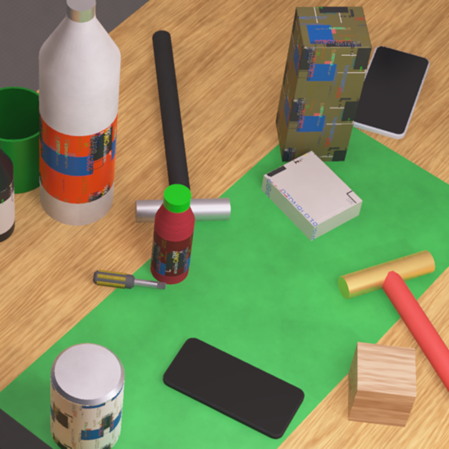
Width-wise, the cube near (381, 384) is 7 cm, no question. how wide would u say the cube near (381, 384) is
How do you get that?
Real size ≈ 7.0 cm (from the question)
No estimate is needed, so the answer is 7.0 cm.
